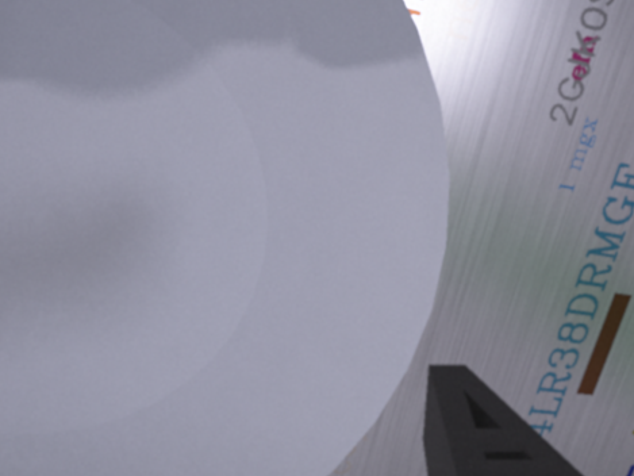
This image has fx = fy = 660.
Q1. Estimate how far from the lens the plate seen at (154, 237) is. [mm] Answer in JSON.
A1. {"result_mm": 208}

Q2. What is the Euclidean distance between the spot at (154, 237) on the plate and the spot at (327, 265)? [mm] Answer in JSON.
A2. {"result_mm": 55}

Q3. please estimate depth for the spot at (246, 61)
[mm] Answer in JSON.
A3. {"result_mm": 193}

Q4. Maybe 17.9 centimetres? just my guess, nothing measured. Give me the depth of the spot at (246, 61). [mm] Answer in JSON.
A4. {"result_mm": 193}

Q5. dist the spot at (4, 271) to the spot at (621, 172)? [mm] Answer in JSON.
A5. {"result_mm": 208}

